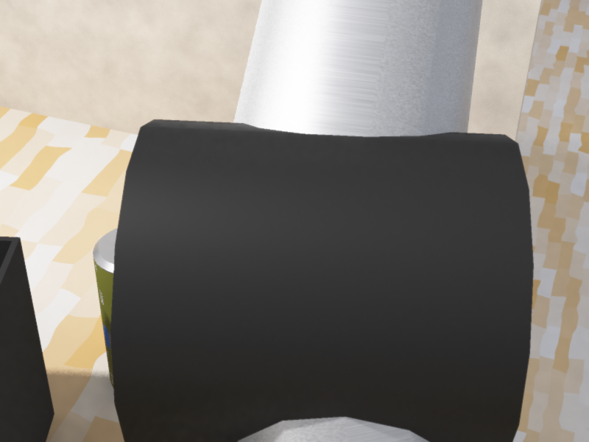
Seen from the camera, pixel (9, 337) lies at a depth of 626 millimetres.
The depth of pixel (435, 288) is 206 millimetres.
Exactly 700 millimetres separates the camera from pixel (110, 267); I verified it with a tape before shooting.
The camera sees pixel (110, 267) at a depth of 700 millimetres.
